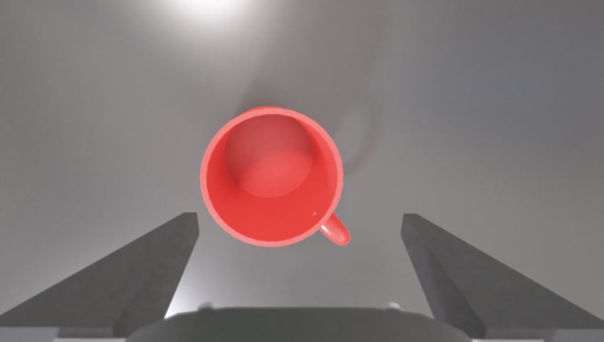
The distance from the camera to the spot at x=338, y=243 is 21.5cm.
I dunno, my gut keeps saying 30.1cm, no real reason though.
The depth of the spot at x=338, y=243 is 21.5cm.
